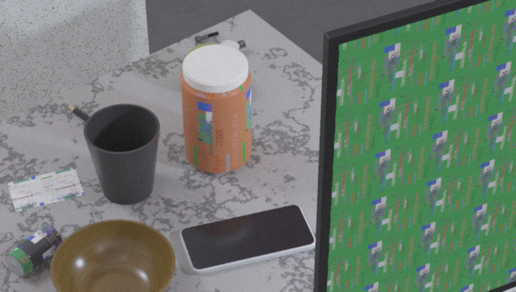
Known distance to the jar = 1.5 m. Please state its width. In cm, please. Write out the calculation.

Depth ≈ 150.0 cm (from the question)
Edge pixels: (182, 109), (251, 108)
Apparent size = √((251 − 182)² + (109 − 108)²) = 69 px
Focal length ≈ 1230 px
Physical size = depth × apparent size ÷ focal length = 150.0 × 69 ÷ 1230 = 8.4 cm
